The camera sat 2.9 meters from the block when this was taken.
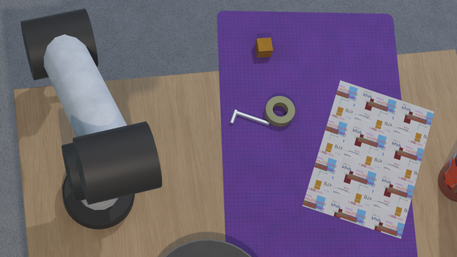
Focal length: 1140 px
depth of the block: 2.9 meters
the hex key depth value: 2.9 meters
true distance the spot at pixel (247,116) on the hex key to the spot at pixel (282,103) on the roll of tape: 0.1 meters
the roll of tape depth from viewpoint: 2.9 meters
